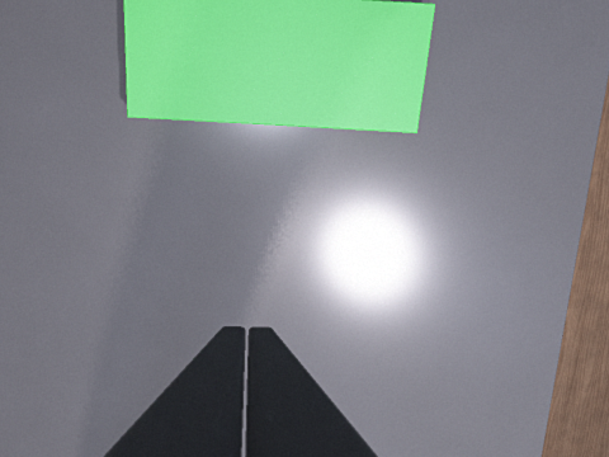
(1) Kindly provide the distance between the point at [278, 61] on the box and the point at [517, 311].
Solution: It comes to 29.1 cm.
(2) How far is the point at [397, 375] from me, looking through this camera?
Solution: About 44.1 cm.
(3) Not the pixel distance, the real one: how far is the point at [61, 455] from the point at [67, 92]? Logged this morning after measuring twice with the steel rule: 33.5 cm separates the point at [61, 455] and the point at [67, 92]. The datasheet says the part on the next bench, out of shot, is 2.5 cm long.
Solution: I get 33.5 cm.
